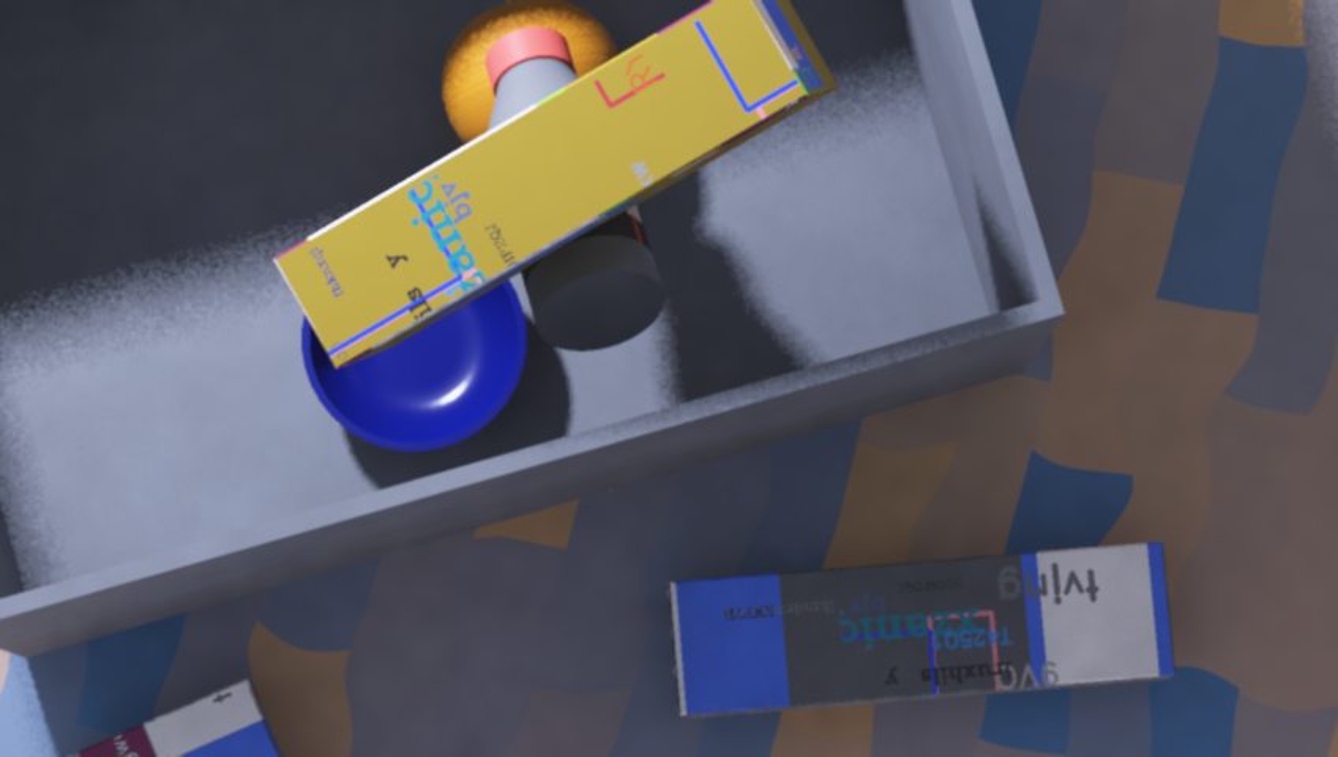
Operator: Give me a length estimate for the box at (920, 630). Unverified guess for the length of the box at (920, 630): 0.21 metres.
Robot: 0.18 metres
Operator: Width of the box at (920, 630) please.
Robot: 0.05 metres
